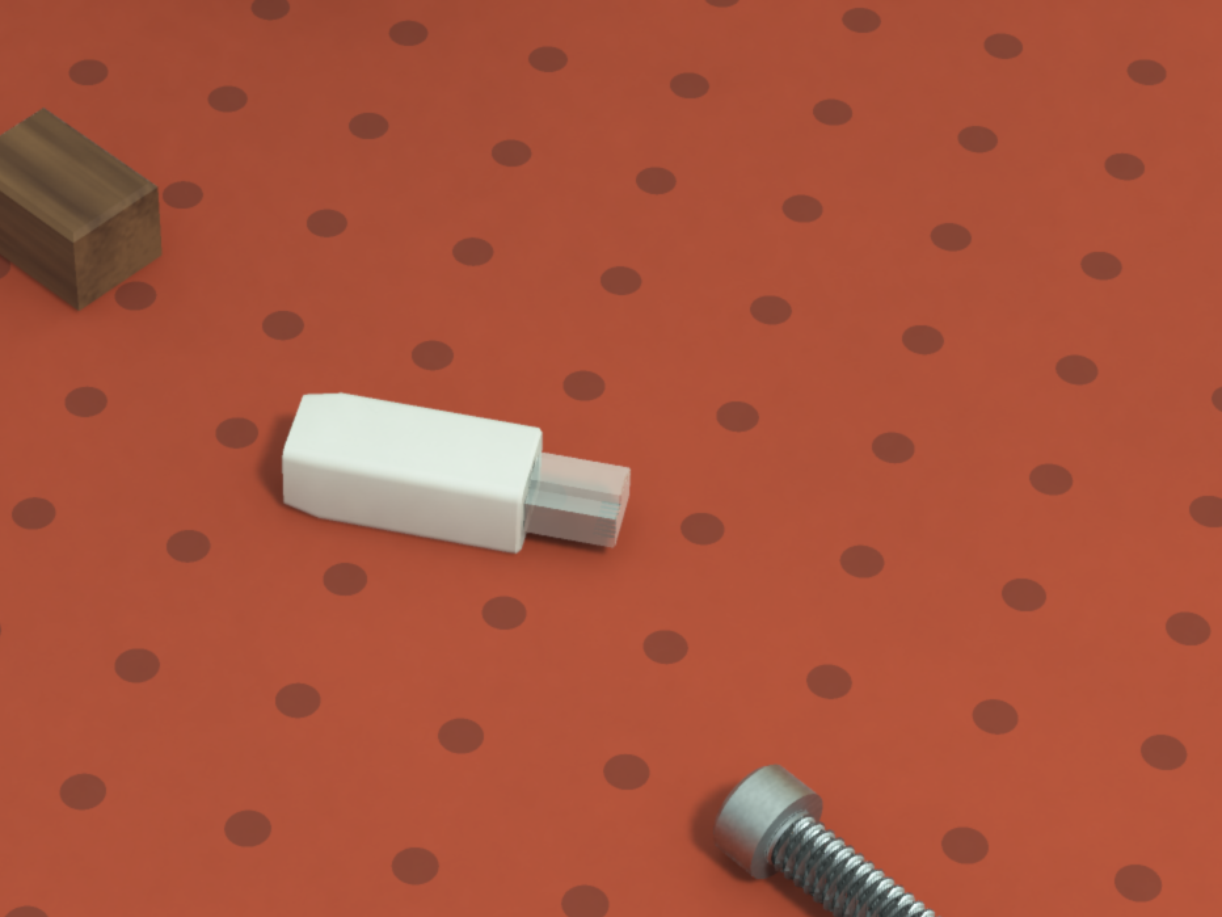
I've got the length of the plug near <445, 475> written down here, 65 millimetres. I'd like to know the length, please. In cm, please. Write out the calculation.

True size ≈ 6.5 cm, as given
Answer: 6.5 cm
